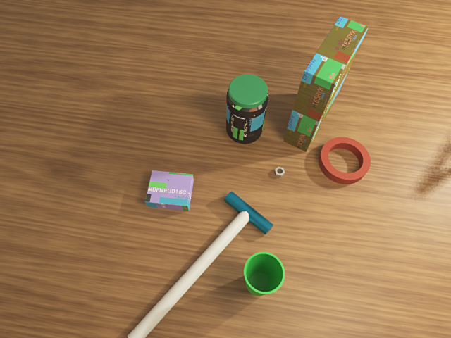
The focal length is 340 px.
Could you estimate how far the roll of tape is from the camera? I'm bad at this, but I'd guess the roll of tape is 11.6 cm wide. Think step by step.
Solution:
Physical size ≈ 10.6 cm
Edge pixels: (321, 149), (367, 172)
Size in pixels = √((367 - 321)² + (172 - 149)²) = 51 px
Depth = focal length × physical size / size in pixels = 340 × 10.6 / 51 = 70.7 cm
